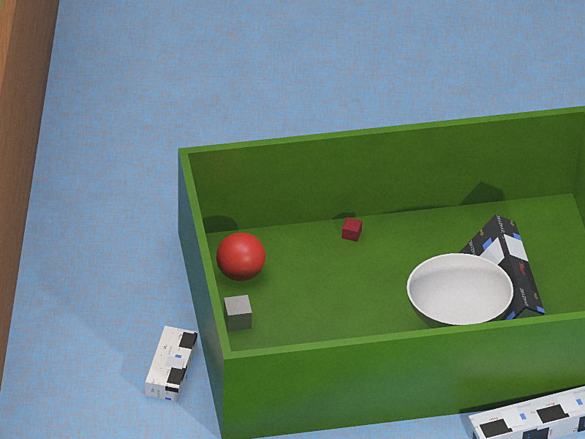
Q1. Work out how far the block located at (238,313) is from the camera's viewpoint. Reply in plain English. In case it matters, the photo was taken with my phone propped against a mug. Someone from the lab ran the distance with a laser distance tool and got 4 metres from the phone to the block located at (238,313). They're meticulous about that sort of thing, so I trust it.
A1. The camera is separated from the block located at (238,313) by 4 metres.

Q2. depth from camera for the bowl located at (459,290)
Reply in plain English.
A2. The bowl located at (459,290) sits 4.02 metres from the camera.

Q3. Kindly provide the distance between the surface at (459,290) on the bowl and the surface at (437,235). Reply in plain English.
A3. The 3D distance between the surface at (459,290) on the bowl and the surface at (437,235) comes to 0.17 metres.

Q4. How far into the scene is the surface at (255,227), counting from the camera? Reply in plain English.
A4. The camera is separated from the surface at (255,227) by 4.17 metres.

